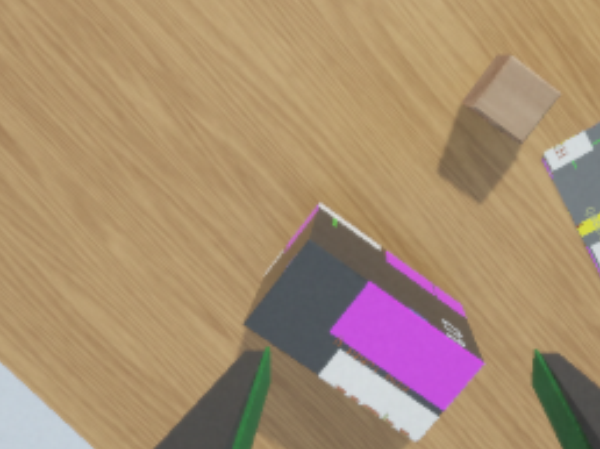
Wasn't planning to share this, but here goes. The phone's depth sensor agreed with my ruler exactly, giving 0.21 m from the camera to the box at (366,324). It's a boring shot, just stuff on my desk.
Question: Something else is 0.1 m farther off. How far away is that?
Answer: 0.31 m.

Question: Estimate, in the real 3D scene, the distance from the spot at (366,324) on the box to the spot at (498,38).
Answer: Roughly 0.136 m.

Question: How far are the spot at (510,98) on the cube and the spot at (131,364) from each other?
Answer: Roughly 0.221 m.

